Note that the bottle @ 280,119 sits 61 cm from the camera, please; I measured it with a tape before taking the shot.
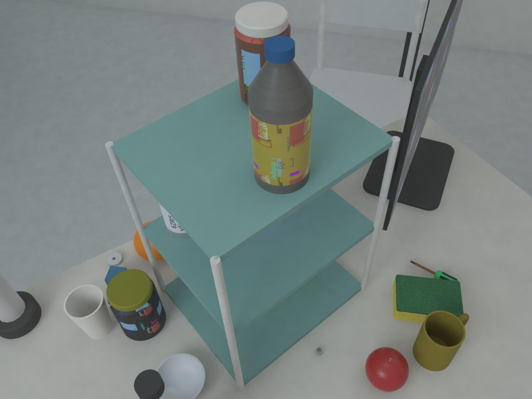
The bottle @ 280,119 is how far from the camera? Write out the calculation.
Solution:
Depth = 61.0 cm, as given
No estimate is needed, so the answer is 61.0 cm.
